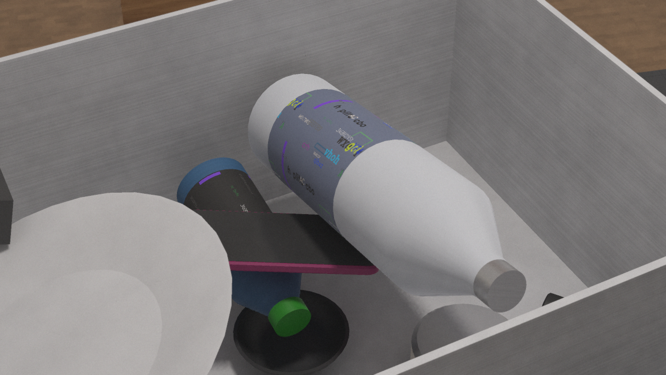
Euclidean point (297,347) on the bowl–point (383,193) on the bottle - 7.5 inches
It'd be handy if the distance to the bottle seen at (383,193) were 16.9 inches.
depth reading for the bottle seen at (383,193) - 31.8 inches
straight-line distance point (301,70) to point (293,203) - 5.3 inches
